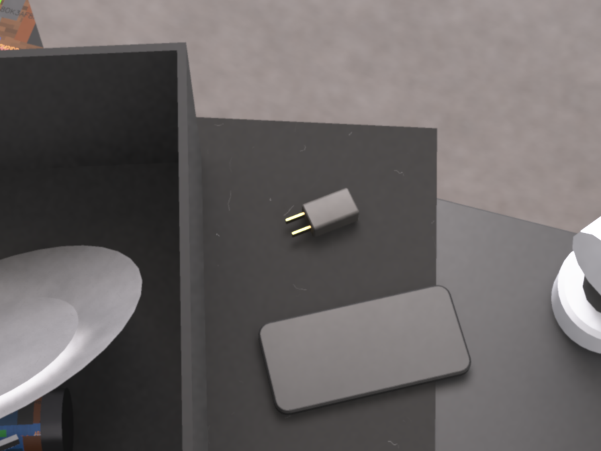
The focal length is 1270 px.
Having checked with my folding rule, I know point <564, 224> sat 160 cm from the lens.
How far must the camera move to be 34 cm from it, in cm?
That would be 126 cm.
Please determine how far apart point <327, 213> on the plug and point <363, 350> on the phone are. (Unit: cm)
Point <327, 213> on the plug and point <363, 350> on the phone are 11.1 cm apart.
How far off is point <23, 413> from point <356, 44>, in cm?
Going straight from point <356, 44> to point <23, 413> covers 64.2 cm.
